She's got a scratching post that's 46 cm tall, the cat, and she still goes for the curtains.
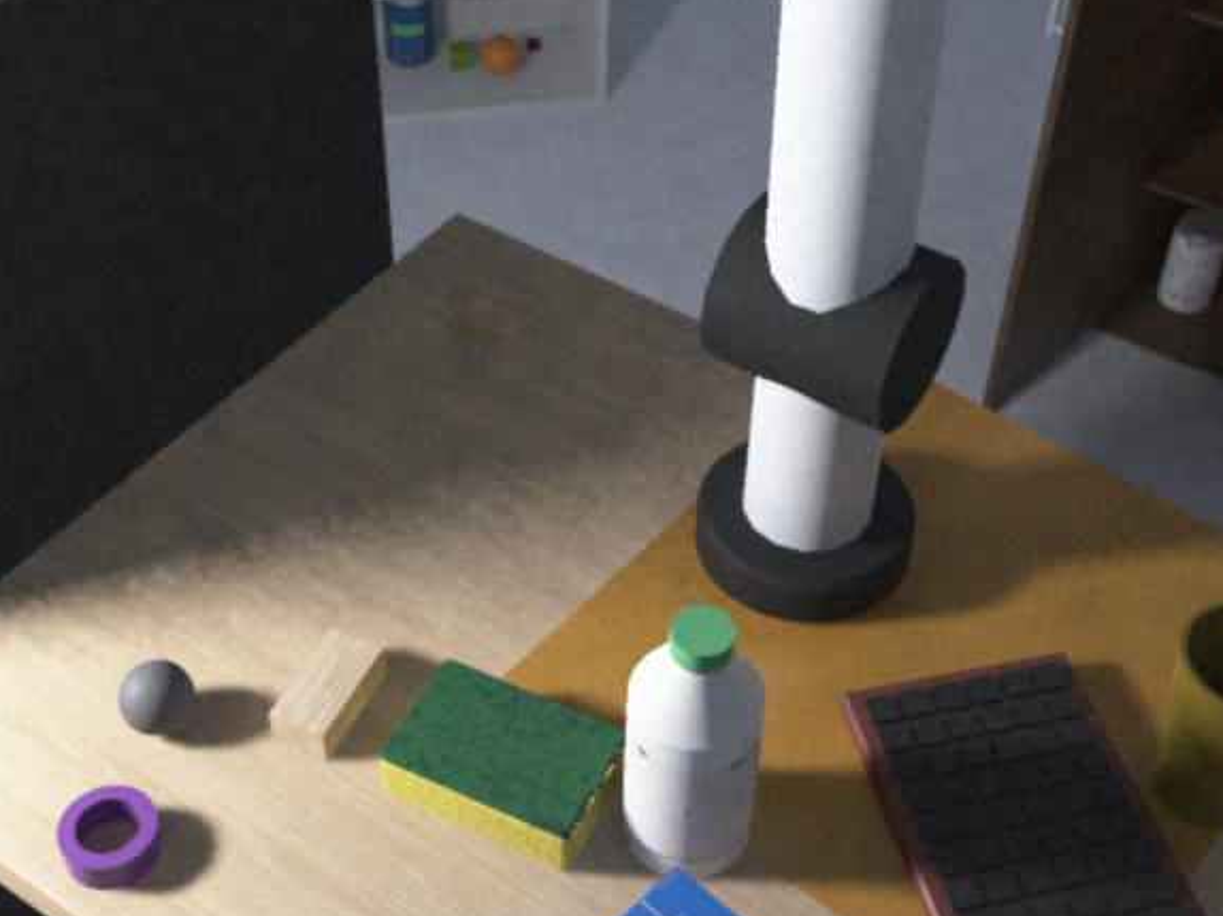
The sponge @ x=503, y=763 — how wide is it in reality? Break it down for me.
Distance from the camera ≈ 92.5 cm
Opposite edges: (472, 829), (533, 693)
Size in the image = sqrt((533 - 472)^2 + (829 - 693)^2) = 149 px
Focal length ≈ 1820 px
Actual size = distance from the camera * size in the image / focal length = 92.5 * 149 / 1820 = 7.6 cm
